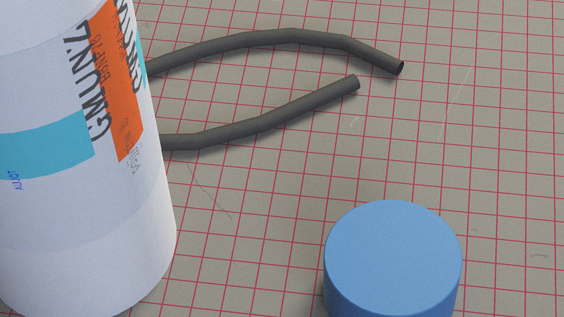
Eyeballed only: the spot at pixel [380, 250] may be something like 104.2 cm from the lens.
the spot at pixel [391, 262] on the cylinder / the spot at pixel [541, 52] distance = 11.8 cm
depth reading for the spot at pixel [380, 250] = 30.3 cm
